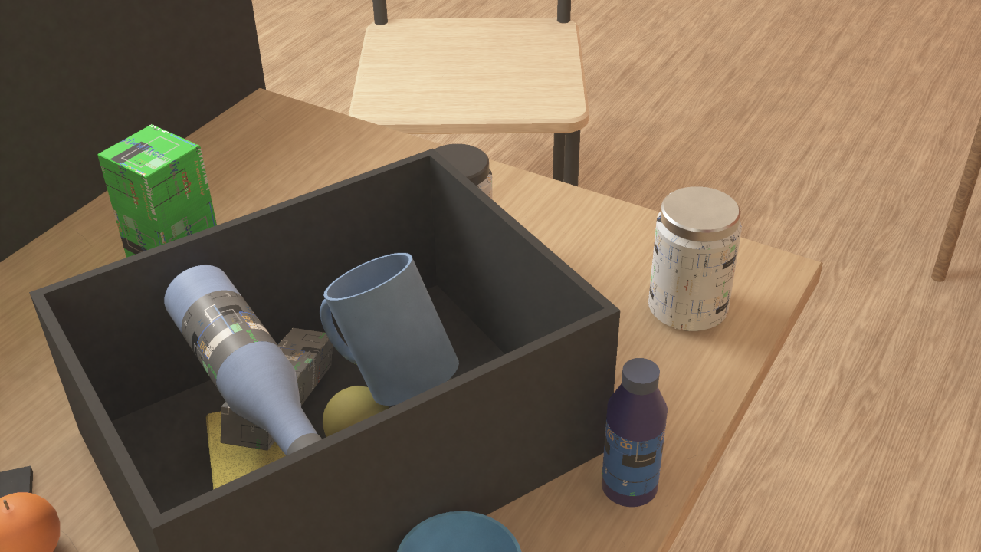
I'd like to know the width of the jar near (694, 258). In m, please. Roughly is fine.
About 0.08m.
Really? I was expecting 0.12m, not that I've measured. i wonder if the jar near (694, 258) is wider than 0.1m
no
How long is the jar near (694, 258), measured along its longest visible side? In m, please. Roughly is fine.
0.15m.
